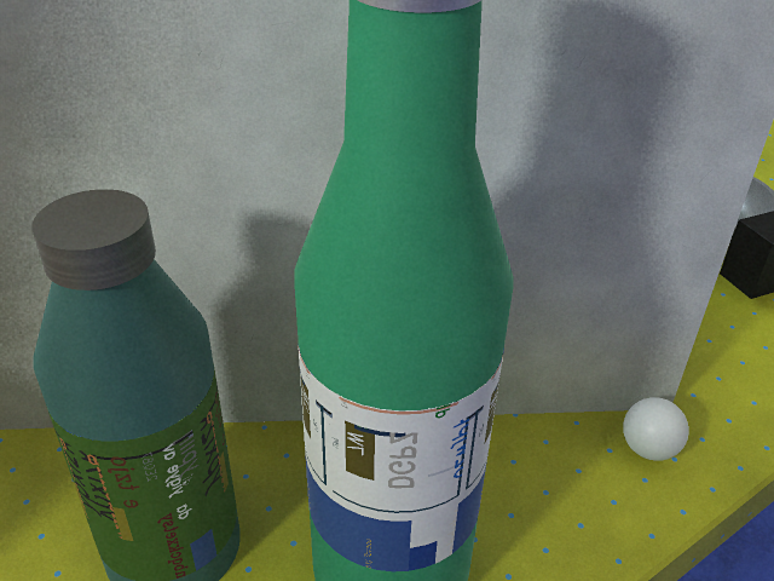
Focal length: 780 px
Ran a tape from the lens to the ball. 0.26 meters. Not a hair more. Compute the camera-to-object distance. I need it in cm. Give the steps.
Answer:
Depth ≈ 26.0 cm, as given
No estimate is needed, so the answer is 26.0 cm.
